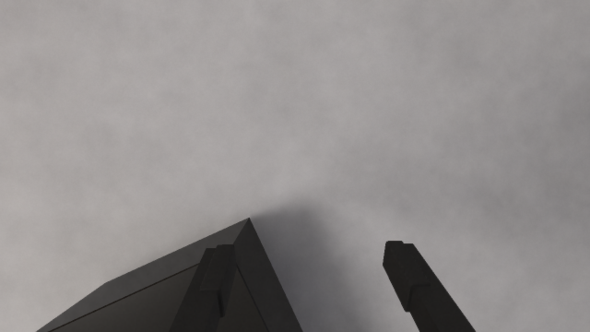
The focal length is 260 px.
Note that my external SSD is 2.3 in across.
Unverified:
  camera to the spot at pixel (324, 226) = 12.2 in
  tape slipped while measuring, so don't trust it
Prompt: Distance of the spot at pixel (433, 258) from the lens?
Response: The depth is 9.9 in.

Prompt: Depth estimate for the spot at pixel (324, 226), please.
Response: About 9.7 in from the camera.

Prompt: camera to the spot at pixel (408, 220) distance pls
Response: The spot at pixel (408, 220) sits about 9.8 in away.

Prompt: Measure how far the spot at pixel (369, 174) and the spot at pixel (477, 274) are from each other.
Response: 5.8 in

